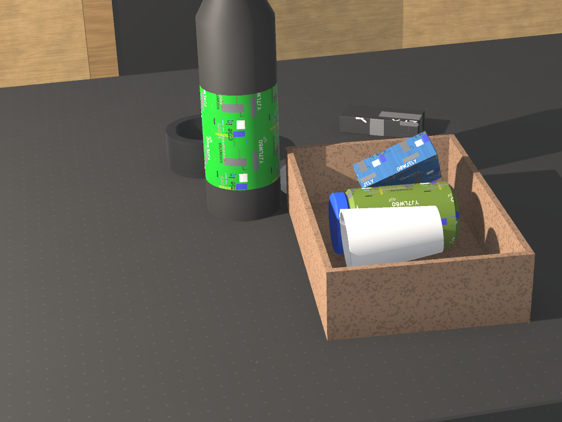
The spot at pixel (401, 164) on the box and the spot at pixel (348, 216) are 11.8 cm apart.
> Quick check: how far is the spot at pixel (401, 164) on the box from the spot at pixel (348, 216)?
11.8 cm
